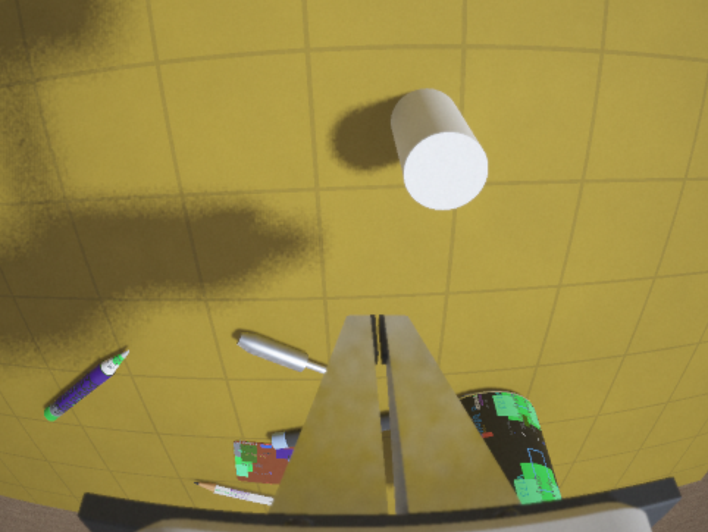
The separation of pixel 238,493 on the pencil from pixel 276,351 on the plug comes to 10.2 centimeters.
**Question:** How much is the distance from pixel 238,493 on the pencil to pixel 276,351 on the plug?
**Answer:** 10.2 centimeters

